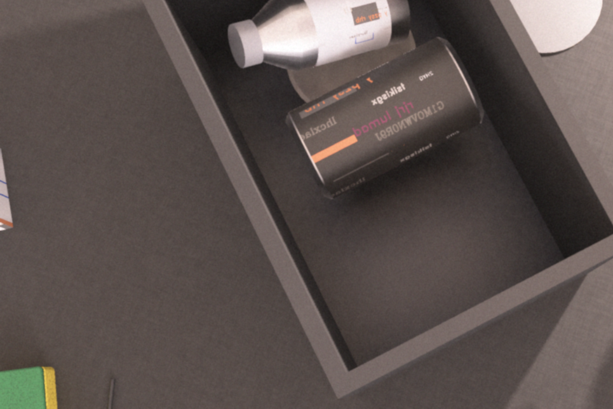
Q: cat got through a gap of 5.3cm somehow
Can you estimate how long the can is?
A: I'd put the can at 12.1cm.
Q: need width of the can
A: roughly 6.4cm
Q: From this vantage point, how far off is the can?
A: 77.5cm or so.
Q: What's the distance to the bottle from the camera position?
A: Somewhere near 78.9cm.
